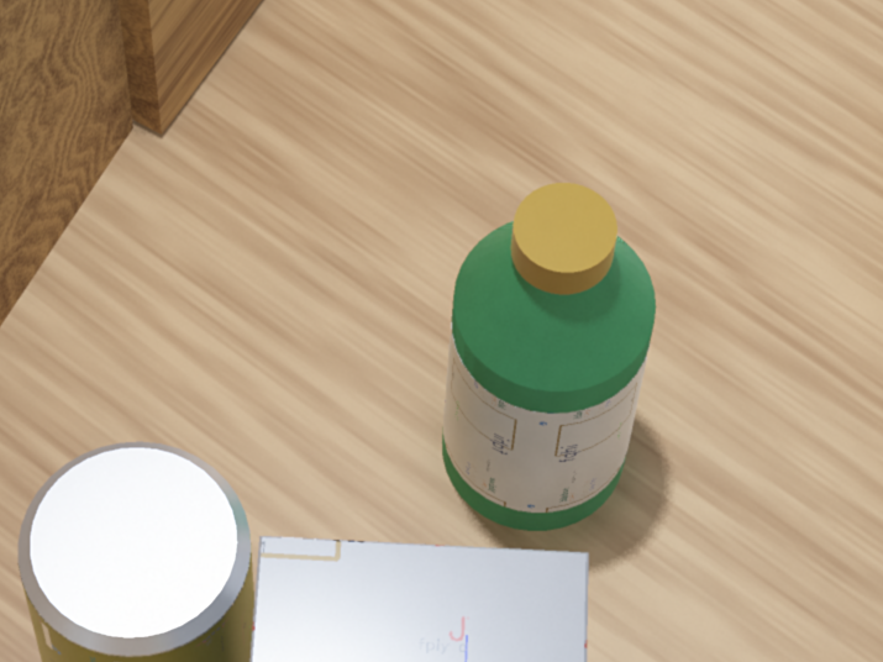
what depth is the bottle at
That's 828 millimeters.
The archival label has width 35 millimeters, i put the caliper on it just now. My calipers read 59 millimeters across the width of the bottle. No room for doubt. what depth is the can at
777 millimeters.
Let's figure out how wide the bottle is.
The stated value is 59 millimeters.
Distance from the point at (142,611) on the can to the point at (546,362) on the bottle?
It comes to 144 millimeters.
